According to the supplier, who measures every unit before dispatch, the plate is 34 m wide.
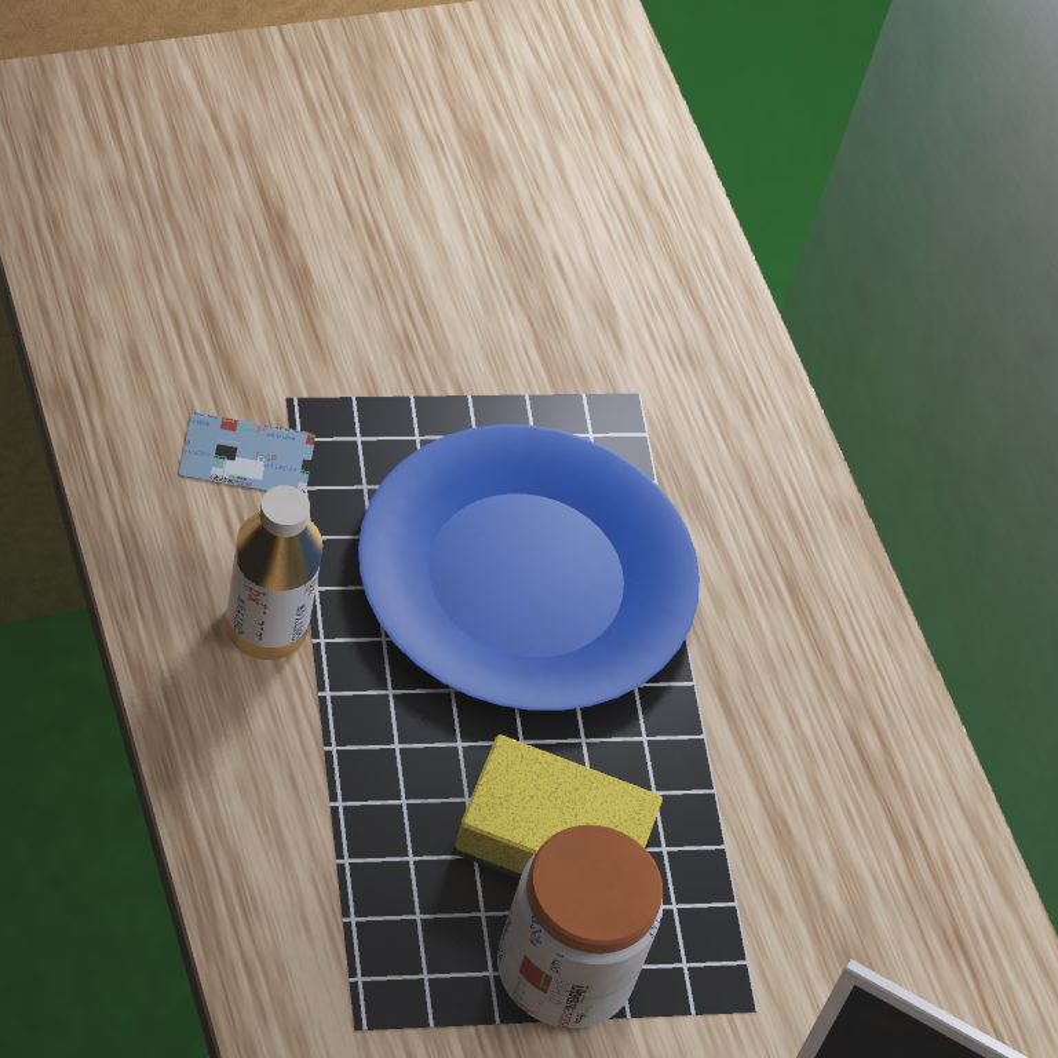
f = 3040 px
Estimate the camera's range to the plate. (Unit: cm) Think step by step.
34 m can't be right, so I'll go by the picture.
Actual size ≈ 22.8 cm
Opposite edges: (365, 513), (692, 622)
Apparent size = √((692 − 365)² + (622 − 513)²) = 345 px
Depth = focal length × actual size ÷ apparent size = 3040 × 22.8 ÷ 345 = 200.9 cm
